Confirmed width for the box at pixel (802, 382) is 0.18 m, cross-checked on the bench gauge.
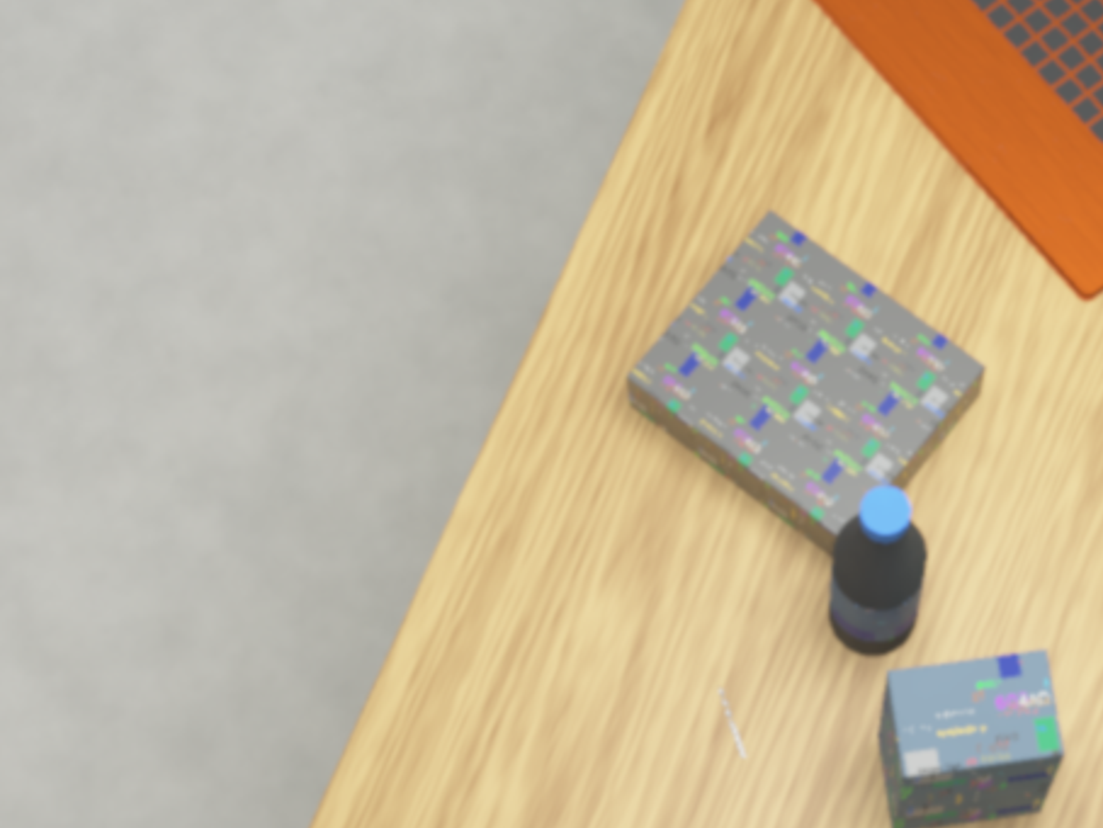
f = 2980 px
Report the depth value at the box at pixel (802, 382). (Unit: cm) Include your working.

True span ≈ 18.0 cm (from the question)
Edges: (693, 300), (918, 469)
Apparent span = sqrt((918 - 693)^2 + (469 - 300)^2) = 281 px
Depth = focal length * true span / apparent span = 2980 * 18.0 / 281 = 190.9 cm
